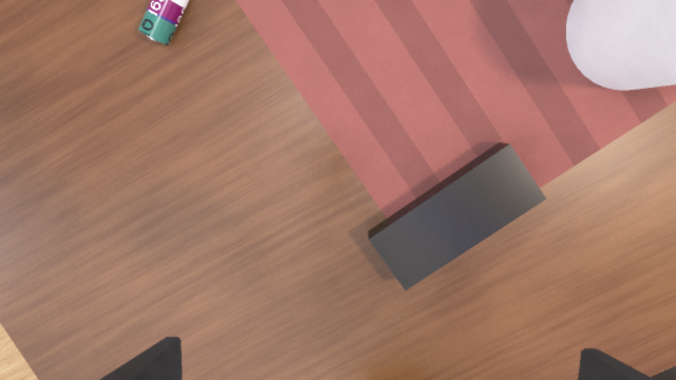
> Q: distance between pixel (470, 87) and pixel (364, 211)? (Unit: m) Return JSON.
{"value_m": 0.115}
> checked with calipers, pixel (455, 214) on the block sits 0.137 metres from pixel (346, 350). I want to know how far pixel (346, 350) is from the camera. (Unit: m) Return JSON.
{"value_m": 0.352}
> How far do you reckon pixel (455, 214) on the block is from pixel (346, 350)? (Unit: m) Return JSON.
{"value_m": 0.137}
